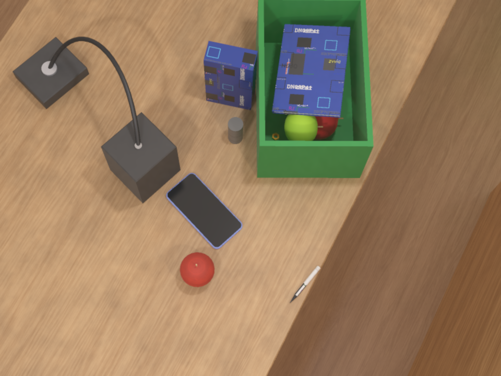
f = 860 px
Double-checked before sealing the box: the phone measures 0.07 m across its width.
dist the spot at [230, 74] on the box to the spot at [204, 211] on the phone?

0.26 m.

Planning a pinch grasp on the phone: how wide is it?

0.07 m.

